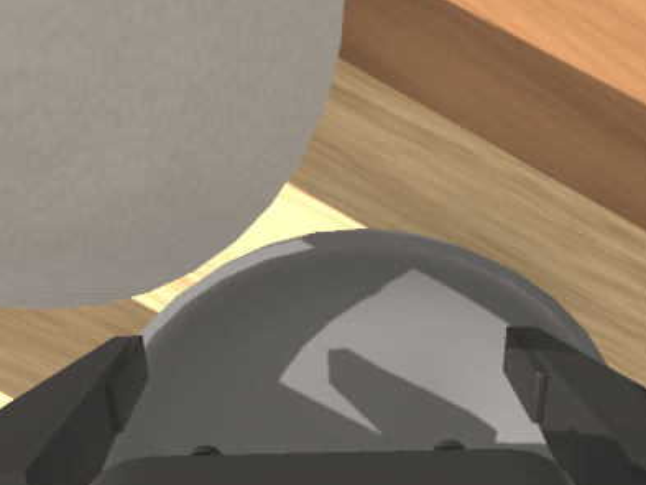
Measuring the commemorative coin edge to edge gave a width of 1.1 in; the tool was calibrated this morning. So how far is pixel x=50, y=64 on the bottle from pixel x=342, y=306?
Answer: about 6.7 in
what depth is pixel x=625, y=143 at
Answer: about 7.2 in
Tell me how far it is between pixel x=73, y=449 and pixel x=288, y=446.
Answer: about 4.7 in
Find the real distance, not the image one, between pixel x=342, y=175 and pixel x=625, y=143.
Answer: about 3.5 in
